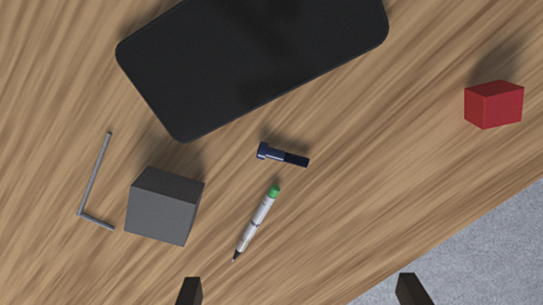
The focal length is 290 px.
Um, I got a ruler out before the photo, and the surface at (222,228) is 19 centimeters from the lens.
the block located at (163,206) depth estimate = 15.6 centimeters
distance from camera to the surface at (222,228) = 19 centimeters
